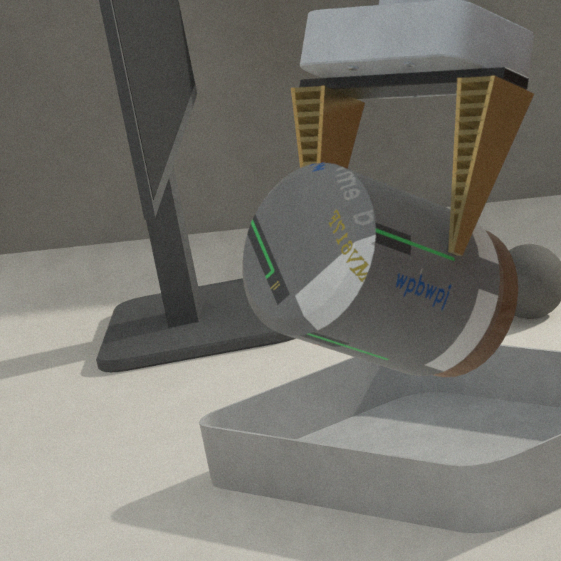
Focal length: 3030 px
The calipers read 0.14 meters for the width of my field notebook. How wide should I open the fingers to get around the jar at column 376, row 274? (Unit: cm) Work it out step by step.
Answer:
Distance ~ 136.3 cm
Edge pixels: (349, 355), (411, 194)
Apparent size = sqrt((411 - 349)**2 + (355 - 194)**2) = 173 px
True size = distance * apparent size / focal length = 136.3 * 173 / 3030 = 7.8 cm
